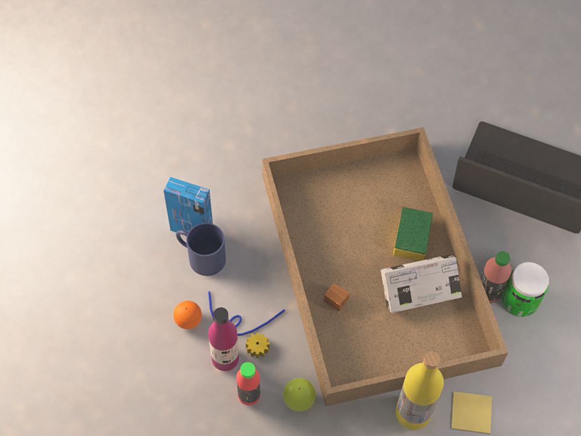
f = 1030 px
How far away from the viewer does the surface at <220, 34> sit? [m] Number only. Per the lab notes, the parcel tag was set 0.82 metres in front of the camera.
2.72
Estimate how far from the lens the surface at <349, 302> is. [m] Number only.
2.33
